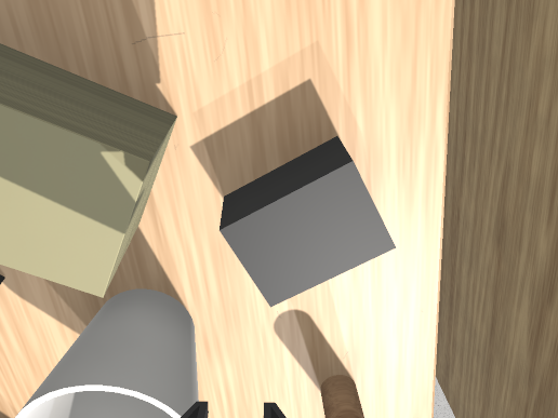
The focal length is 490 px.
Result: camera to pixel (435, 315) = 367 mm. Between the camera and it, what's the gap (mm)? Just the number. 367
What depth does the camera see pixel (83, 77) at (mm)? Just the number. 285
